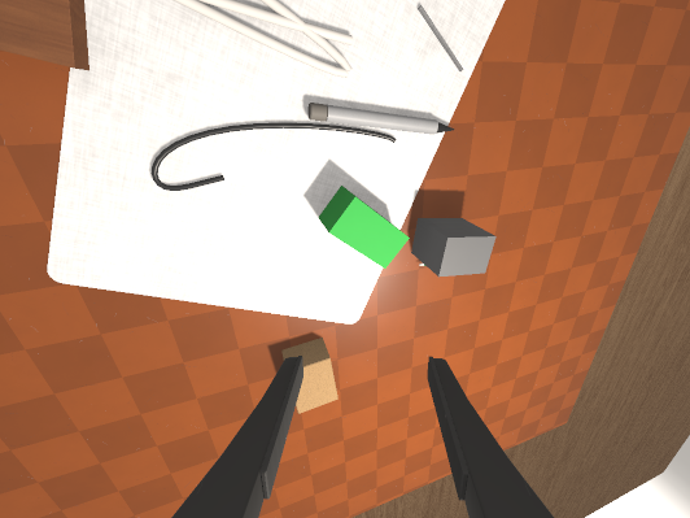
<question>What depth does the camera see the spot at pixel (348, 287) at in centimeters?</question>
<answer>37 cm, roughly.</answer>
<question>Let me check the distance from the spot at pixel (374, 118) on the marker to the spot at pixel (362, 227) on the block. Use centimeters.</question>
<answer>The distance is about 9.6 cm.</answer>
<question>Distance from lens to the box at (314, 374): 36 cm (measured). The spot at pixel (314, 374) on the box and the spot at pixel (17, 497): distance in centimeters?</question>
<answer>I get 32.7 cm.</answer>
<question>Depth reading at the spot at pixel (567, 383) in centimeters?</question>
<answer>Depth: 63.4 cm.</answer>
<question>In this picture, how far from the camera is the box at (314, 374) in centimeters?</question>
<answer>36 cm, as you mentioned.</answer>
